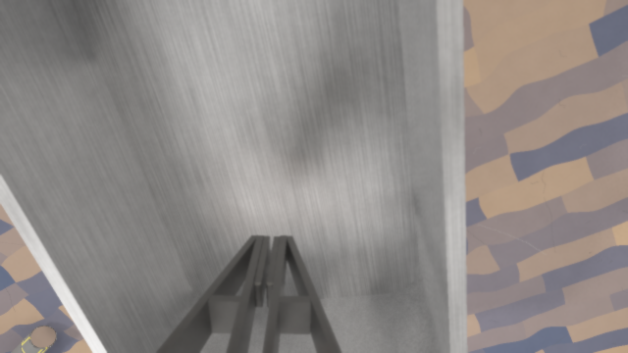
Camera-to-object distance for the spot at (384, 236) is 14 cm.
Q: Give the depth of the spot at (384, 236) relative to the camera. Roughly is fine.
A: 14 cm.
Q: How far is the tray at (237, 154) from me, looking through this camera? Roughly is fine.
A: About 13 cm.
